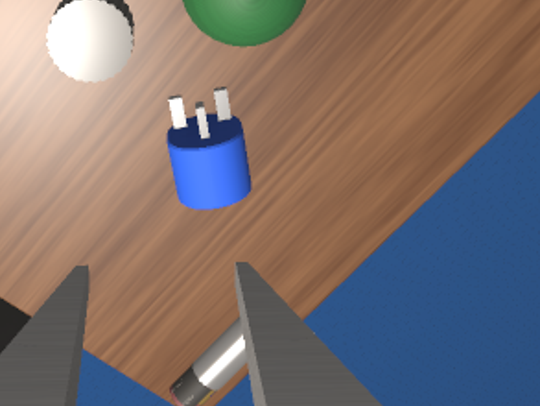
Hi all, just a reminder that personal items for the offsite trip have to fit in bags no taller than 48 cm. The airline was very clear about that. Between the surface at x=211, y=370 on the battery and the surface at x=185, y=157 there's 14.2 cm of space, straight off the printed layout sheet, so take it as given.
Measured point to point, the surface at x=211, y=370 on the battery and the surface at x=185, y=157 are 14.2 cm apart.
